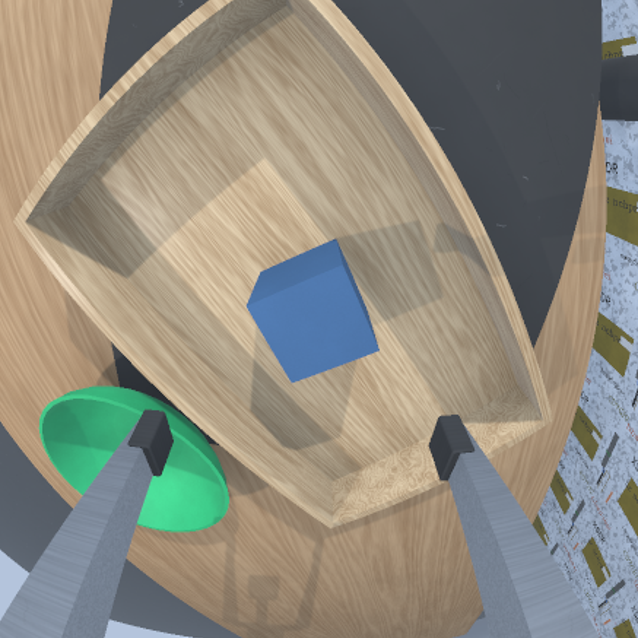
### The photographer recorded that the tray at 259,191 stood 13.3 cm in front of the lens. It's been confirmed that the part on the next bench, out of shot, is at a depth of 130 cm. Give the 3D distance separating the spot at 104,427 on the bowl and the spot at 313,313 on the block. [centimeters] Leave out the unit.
16.9

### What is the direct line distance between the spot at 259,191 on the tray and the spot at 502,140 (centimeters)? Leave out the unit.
10.7

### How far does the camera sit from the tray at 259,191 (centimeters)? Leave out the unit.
13.3

